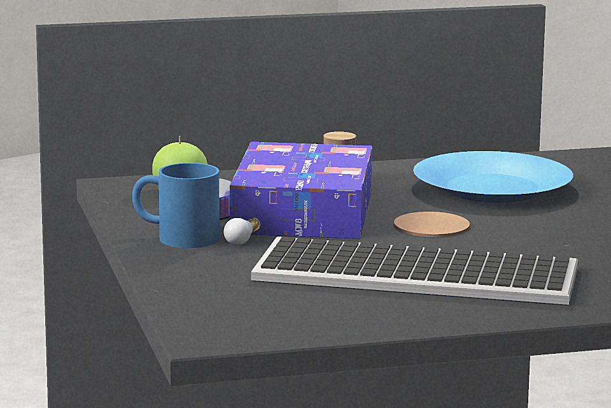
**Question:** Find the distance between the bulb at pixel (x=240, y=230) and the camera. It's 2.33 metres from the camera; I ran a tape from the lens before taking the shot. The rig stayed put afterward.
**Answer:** 2.33 metres from the camera.

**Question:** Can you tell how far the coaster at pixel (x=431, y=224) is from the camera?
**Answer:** The depth is 2.42 metres.

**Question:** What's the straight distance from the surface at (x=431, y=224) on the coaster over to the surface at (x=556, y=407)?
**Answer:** 1.92 metres

